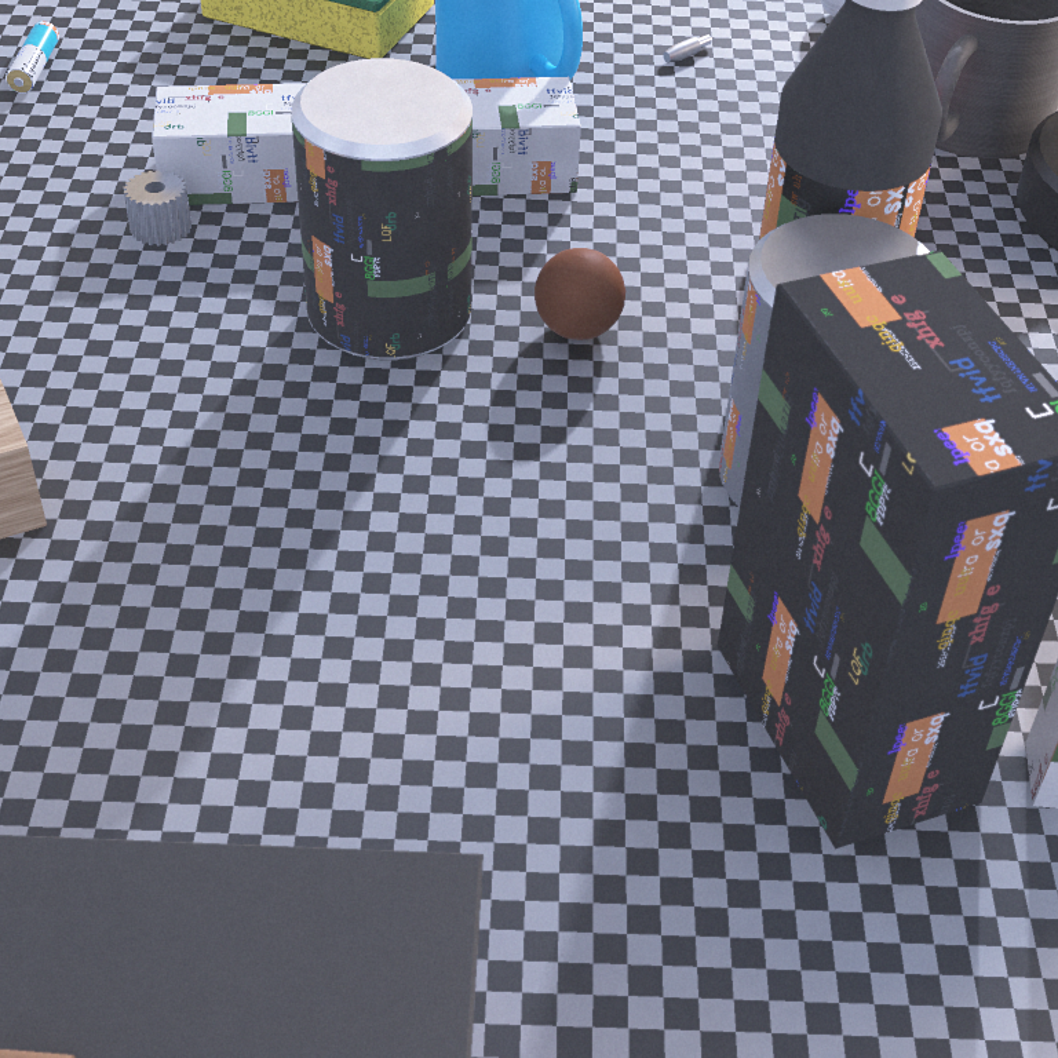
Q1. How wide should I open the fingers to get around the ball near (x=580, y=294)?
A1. 1.5 inches

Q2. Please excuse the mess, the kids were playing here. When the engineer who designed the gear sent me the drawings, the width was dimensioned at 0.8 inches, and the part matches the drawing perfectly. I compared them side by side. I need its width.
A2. 0.8 inches

